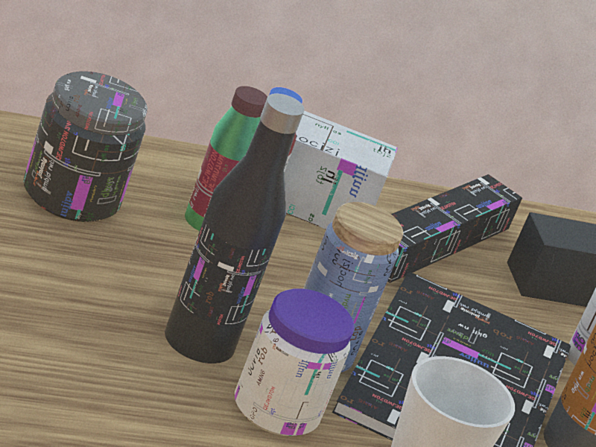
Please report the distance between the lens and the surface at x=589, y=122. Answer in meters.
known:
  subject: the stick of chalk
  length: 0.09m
2.35m
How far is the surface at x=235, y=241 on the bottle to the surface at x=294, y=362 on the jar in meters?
0.11m
